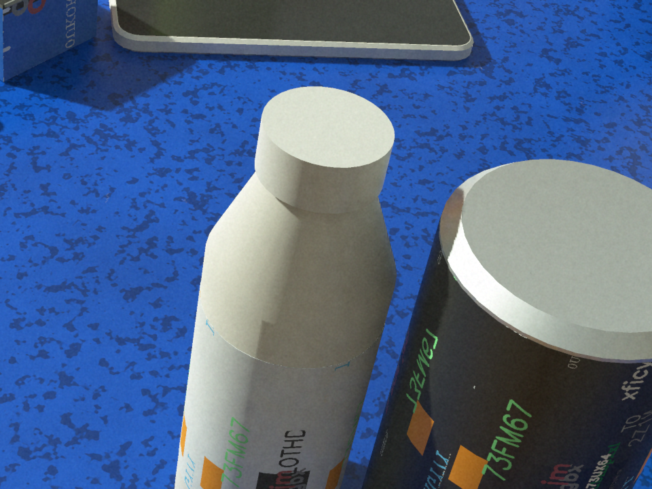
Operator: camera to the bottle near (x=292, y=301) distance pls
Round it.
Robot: Roughly 28cm
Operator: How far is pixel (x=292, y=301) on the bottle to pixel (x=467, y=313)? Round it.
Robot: Roughly 4cm
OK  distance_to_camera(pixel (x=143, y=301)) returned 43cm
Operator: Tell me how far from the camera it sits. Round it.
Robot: 43cm
